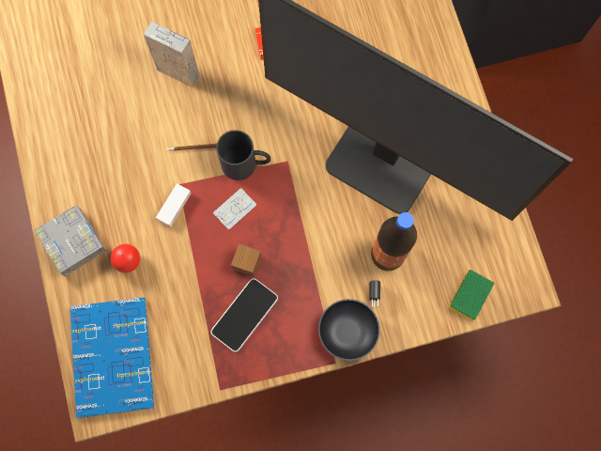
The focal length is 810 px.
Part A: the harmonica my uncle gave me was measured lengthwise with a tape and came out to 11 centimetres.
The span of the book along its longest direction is 24 centimetres.
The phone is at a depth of 176 centimetres.
